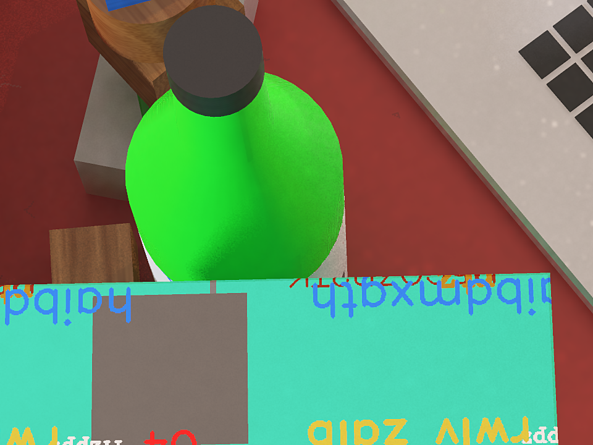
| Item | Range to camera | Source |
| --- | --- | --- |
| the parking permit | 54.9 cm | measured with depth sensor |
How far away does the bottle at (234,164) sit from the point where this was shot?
77 cm
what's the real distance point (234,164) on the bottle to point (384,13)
27.4 cm
